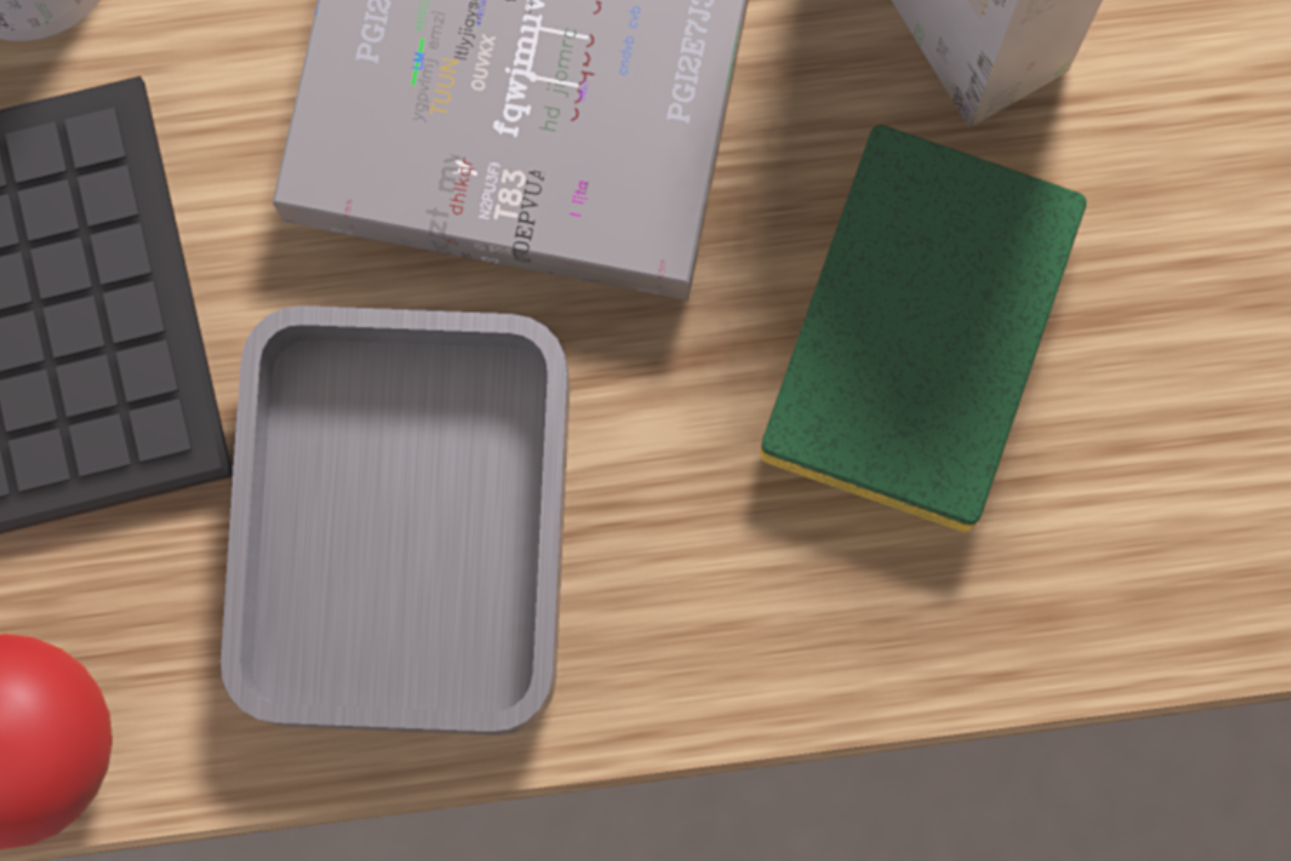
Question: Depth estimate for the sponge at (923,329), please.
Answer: 1045 mm

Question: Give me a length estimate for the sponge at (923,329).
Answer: 111 mm

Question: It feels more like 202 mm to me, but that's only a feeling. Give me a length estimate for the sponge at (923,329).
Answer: 111 mm

